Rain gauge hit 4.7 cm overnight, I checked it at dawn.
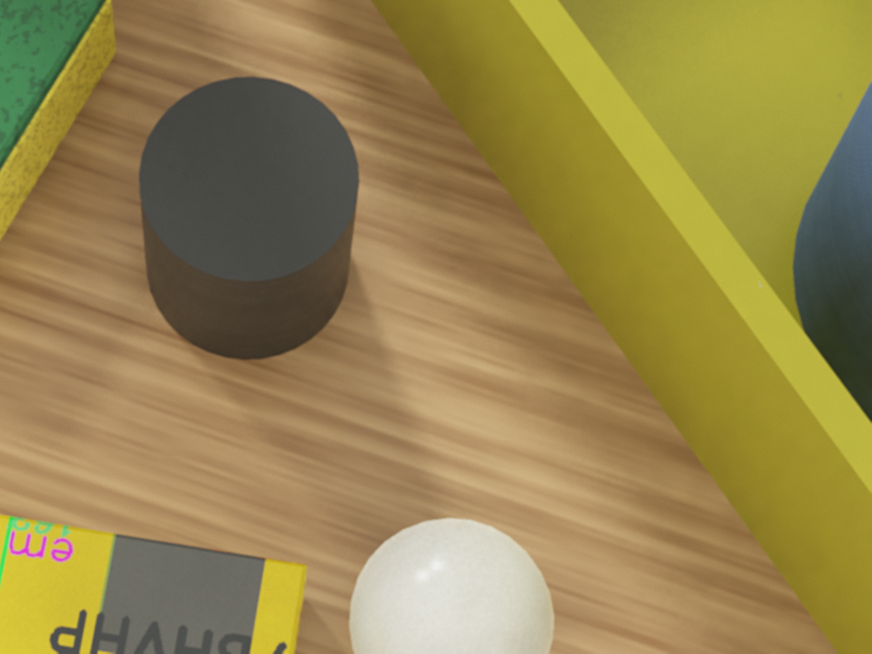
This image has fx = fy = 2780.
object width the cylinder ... 4.1 cm.
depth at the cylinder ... 54.2 cm.
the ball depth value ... 52.5 cm.
